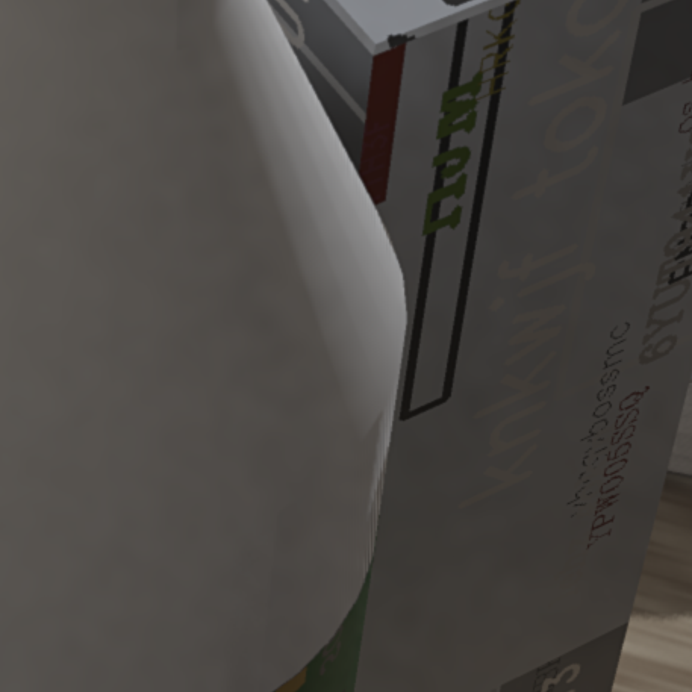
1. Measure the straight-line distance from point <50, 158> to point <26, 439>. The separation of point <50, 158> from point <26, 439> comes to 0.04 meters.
0.04 meters
